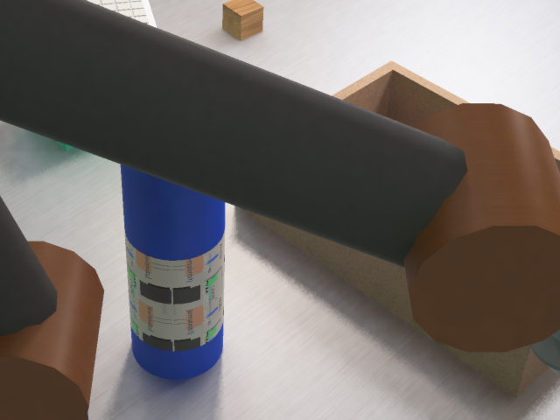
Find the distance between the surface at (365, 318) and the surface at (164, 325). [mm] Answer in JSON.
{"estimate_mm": 224}
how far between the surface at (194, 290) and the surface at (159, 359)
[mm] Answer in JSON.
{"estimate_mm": 96}
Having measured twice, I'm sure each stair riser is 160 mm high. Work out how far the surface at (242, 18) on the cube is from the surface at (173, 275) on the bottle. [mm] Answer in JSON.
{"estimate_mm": 601}
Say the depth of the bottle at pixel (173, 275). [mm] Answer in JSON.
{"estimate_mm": 957}
